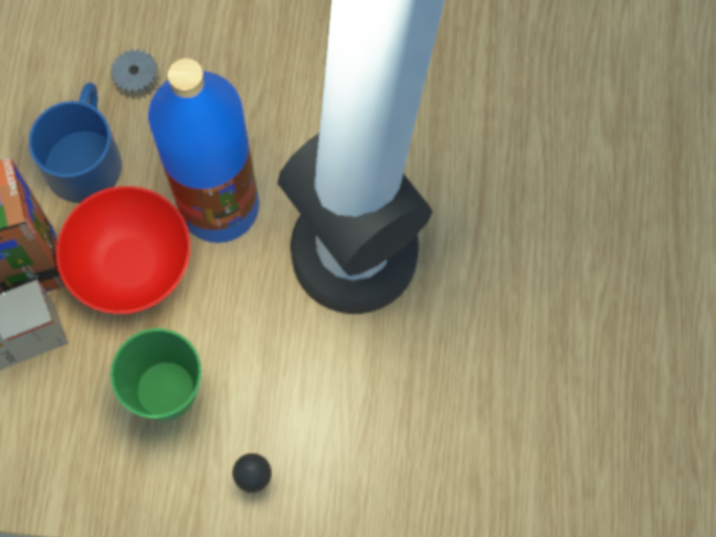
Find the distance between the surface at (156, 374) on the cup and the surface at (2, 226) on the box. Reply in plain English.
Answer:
About 0.25 m.
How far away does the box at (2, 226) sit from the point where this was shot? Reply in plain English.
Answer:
Maybe 1.26 m.
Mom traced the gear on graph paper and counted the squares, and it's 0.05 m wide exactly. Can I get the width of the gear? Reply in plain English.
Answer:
No need to estimate: it's 0.05 m.
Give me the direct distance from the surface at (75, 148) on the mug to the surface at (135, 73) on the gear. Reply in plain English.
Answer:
Straight line: 0.11 m.
